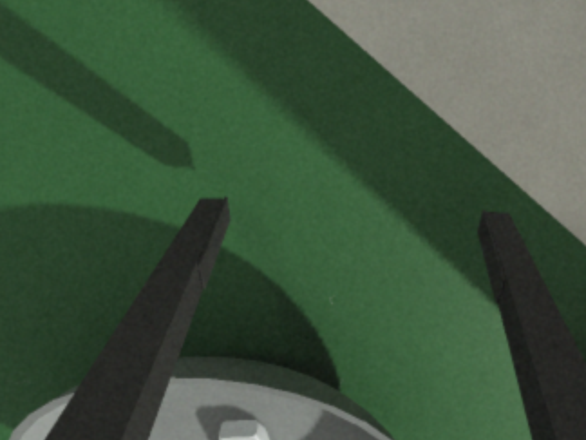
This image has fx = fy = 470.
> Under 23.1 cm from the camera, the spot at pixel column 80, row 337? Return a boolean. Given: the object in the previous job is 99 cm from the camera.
True
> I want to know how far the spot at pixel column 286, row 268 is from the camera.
~15.5 cm.
